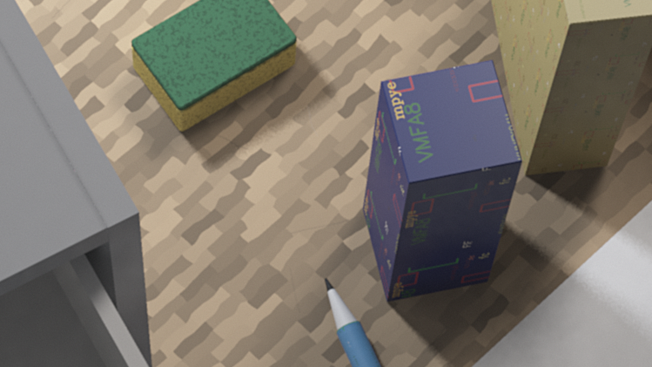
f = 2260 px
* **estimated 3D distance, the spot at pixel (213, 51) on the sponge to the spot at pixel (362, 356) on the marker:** 237 mm
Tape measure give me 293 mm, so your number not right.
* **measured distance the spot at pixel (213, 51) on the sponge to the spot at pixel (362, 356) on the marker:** 293 mm
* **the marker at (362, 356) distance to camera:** 1836 mm
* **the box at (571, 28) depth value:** 1693 mm
